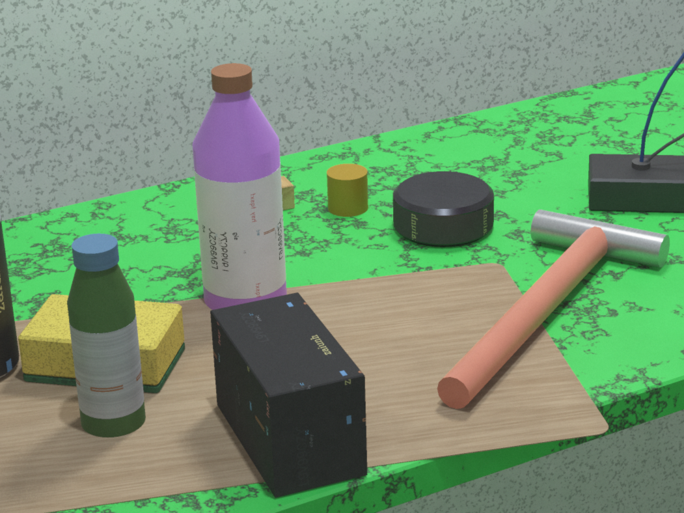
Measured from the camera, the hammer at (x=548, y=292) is 125.7 cm away.
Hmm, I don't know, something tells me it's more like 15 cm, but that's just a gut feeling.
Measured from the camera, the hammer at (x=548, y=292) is 125.7 cm away.
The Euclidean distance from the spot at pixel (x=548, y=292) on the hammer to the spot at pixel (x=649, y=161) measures 24 cm.
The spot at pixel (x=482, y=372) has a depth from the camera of 116.2 cm.
